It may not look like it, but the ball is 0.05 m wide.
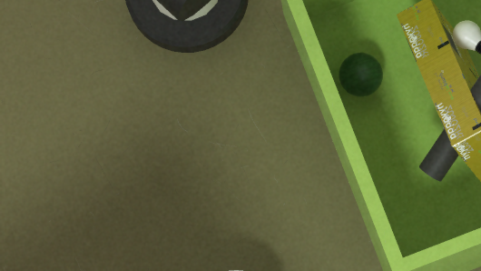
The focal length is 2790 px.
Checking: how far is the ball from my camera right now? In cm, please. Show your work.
Real size ≈ 5.0 cm (from the question)
Opposite edges: (338, 75), (382, 75)
Size in the image = 382 − 338 = 44 px
Depth = focal length × real size / size in the image = 2790 × 5.0 / 44 = 317.0 cm
